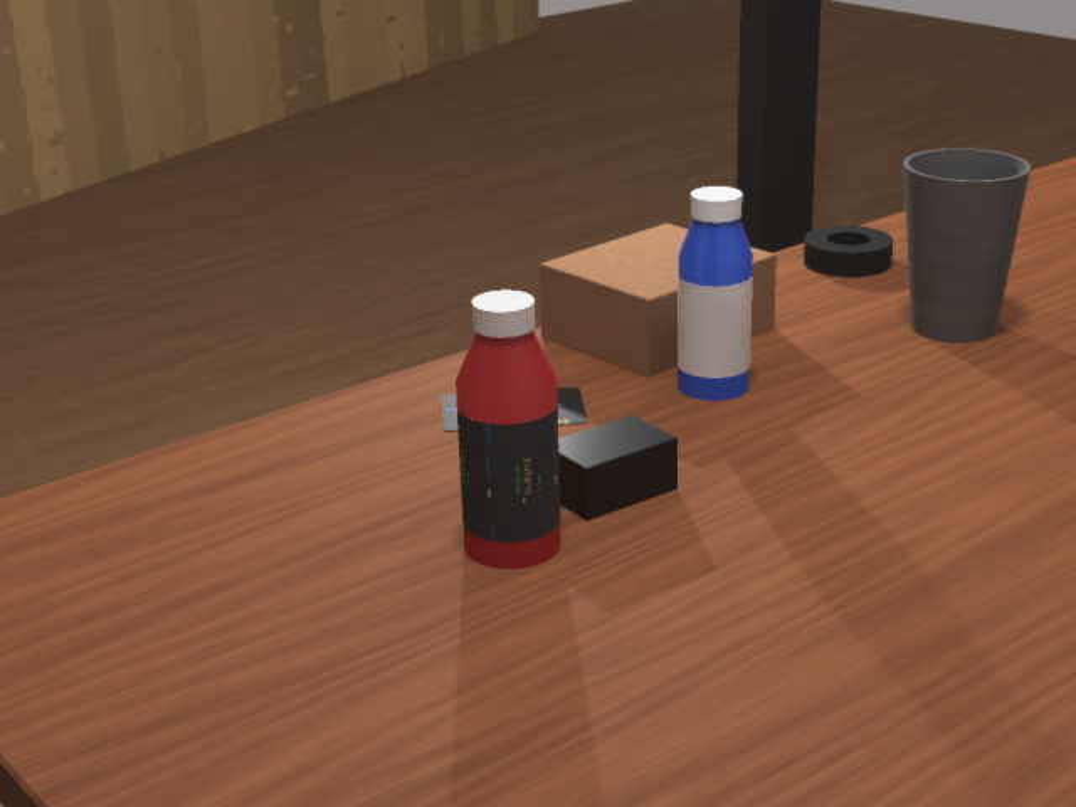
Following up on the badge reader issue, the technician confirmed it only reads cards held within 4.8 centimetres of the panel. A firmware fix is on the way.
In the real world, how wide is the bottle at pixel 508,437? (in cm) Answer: 4.7 centimetres
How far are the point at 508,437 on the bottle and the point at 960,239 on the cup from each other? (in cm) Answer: 39.6 centimetres
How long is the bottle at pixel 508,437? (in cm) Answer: 13.8 centimetres
